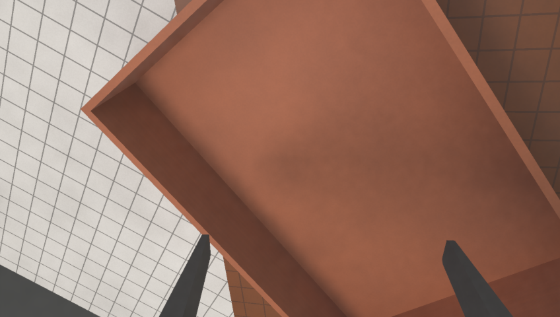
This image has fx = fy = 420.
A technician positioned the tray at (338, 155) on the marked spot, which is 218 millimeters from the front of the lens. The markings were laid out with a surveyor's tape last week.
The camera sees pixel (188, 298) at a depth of 141 millimeters.
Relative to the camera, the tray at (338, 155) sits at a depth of 218 millimeters.
